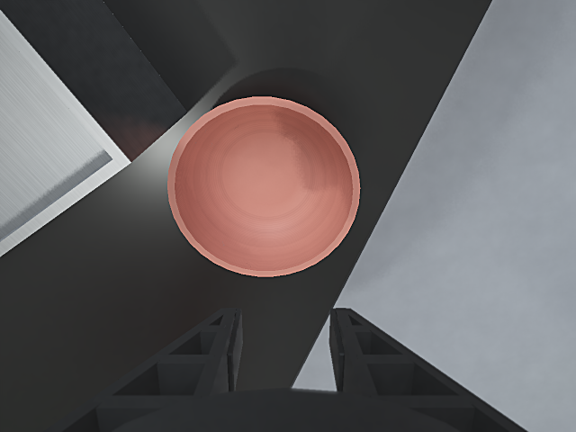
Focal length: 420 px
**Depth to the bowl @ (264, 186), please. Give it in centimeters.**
~20.1 cm

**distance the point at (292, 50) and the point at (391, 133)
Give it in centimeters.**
~5.8 cm

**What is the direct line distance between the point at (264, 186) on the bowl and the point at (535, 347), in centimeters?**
~111.4 cm

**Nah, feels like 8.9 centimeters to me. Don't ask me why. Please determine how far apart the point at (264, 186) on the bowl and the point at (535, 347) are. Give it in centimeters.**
~111.4 cm

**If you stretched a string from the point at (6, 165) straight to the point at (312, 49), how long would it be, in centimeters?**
~15.1 cm

